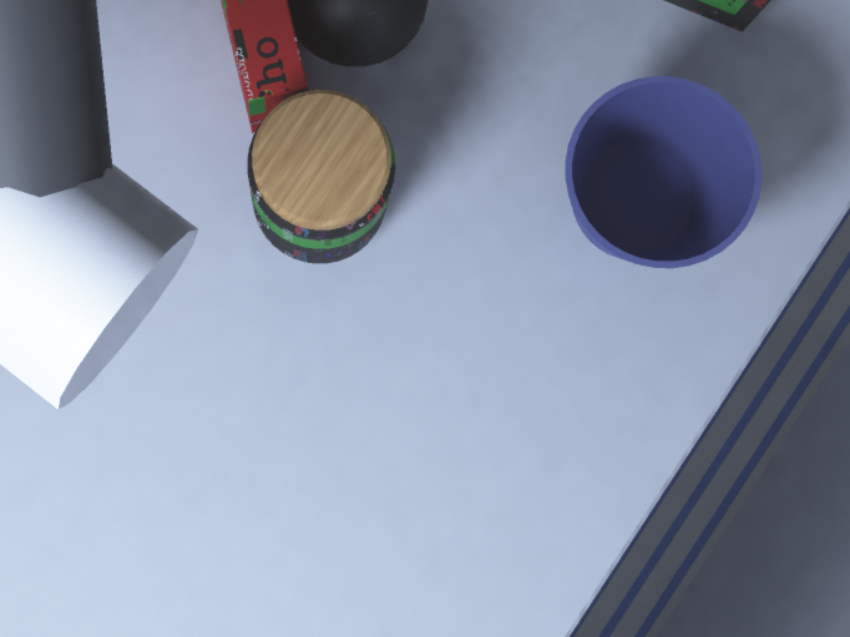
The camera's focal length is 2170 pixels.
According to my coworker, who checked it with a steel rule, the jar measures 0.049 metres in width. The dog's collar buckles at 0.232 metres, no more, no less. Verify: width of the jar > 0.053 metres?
Nope
